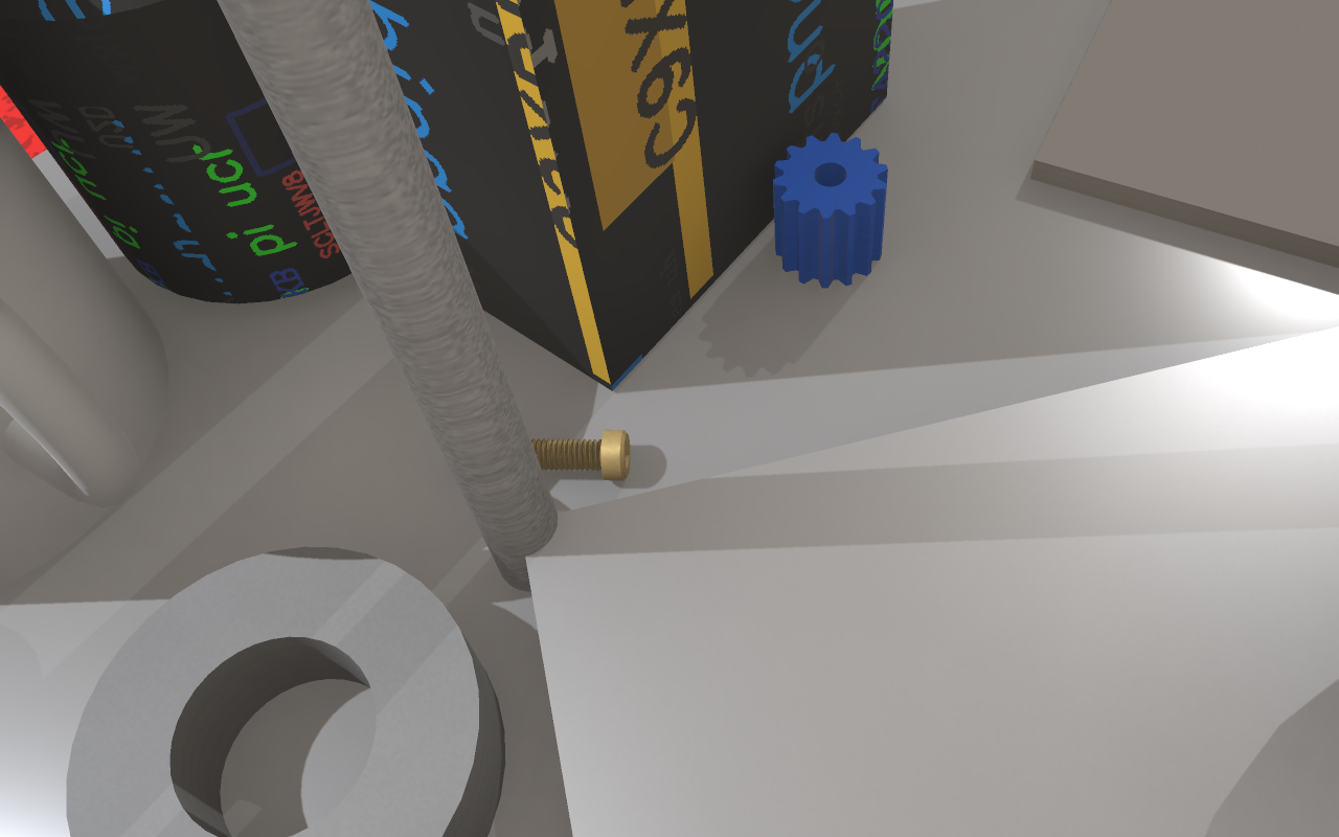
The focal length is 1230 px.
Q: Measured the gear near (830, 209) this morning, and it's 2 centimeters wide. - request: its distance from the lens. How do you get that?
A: Real size = 2.0 cm (as stated)
Edges: (774, 207), (884, 214)
Size in pixels = √((884 − 774)² + (214 − 207)²) = 110 px
Distance = focal length × real size / size in pixels = 1230 × 2.0 / 110 = 22.4 cm
